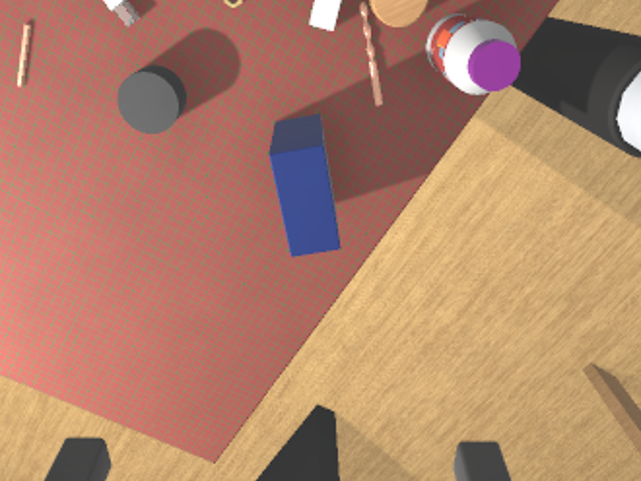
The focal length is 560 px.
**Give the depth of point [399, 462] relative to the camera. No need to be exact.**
77in

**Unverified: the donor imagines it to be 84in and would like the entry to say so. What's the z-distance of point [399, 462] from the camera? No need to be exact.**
77in

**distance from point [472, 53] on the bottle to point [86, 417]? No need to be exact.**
73in

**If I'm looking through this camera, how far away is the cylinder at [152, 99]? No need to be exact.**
17in

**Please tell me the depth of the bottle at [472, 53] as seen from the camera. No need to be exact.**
14in

